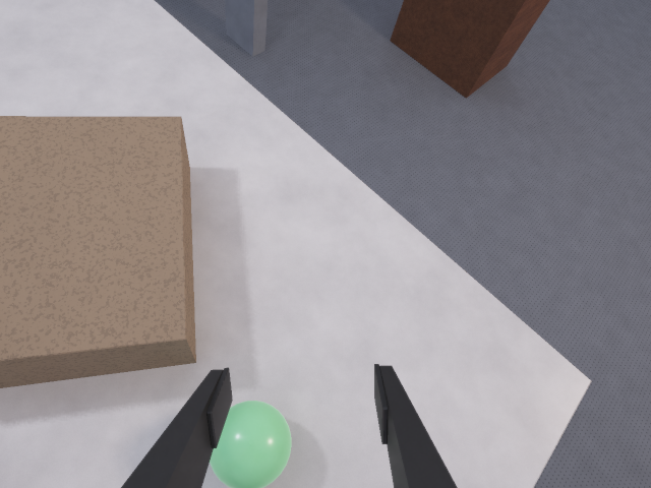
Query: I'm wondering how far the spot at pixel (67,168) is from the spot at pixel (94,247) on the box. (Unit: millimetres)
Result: About 87 millimeters apart.
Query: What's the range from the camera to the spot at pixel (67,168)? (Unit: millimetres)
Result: The depth is 375 millimeters.
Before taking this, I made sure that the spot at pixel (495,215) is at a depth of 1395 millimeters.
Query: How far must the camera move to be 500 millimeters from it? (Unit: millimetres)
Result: Going by the figure you gave, it's 895 millimeters.
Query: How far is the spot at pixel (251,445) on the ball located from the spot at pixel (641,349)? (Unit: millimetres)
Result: 1383 millimeters
